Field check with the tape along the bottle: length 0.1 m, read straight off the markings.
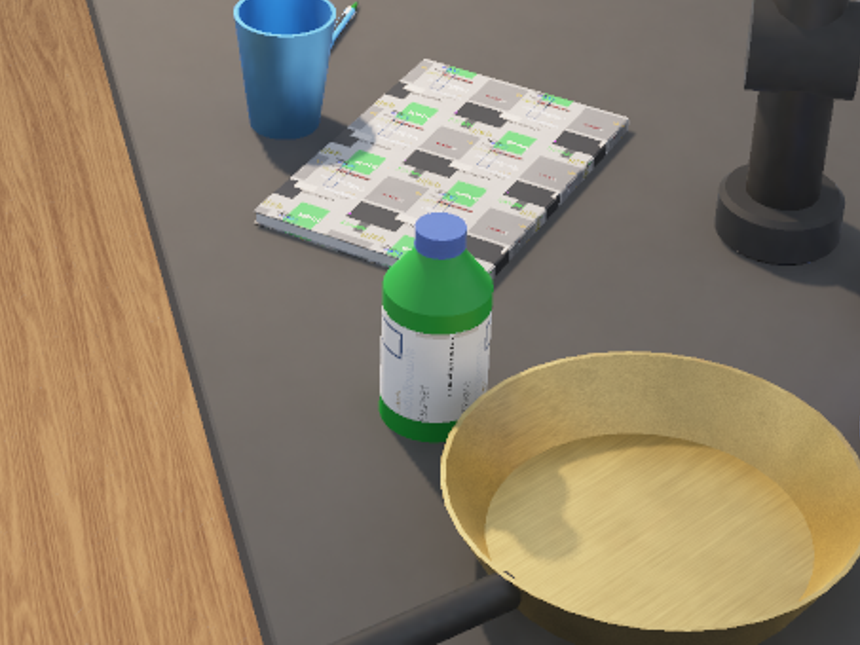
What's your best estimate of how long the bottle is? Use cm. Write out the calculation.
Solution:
True size ~ 10.0 cm, as given
Answer: 10.0 cm
